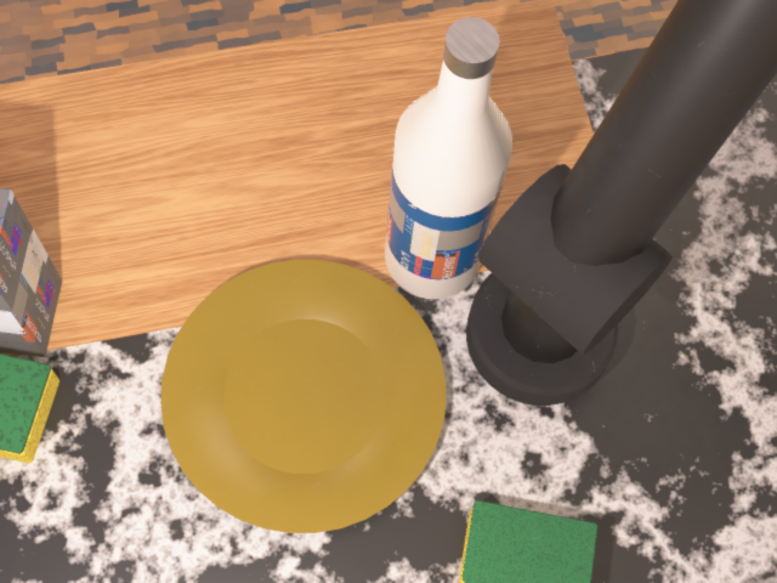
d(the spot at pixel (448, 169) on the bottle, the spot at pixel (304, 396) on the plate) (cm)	23.7
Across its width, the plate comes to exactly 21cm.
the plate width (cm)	21
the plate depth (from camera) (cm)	90.1
